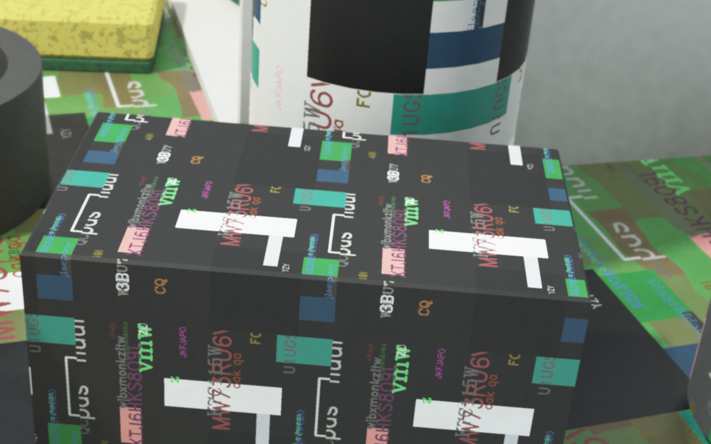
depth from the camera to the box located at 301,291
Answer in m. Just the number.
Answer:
0.268
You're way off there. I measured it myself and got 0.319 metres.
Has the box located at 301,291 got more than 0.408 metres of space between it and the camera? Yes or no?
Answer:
no
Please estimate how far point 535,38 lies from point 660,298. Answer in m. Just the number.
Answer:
0.134
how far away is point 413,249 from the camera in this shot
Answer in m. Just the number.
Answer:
0.331
